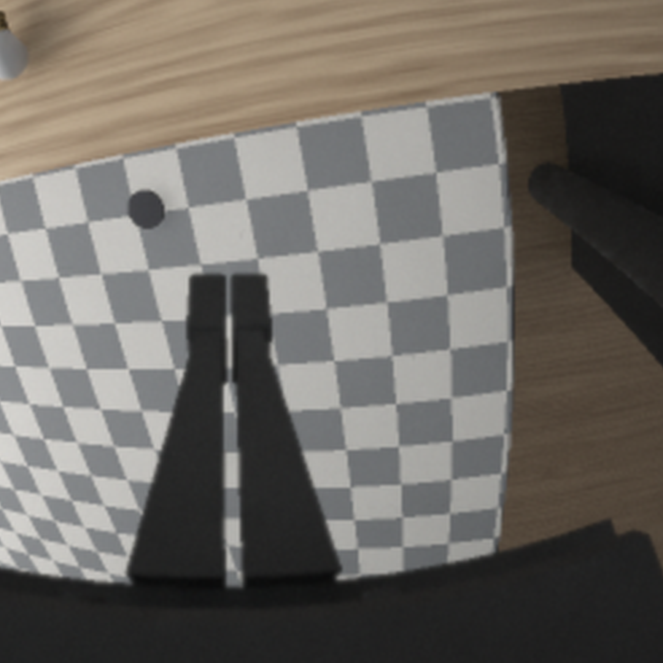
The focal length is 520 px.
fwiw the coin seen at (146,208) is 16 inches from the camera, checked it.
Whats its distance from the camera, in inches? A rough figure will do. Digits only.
16
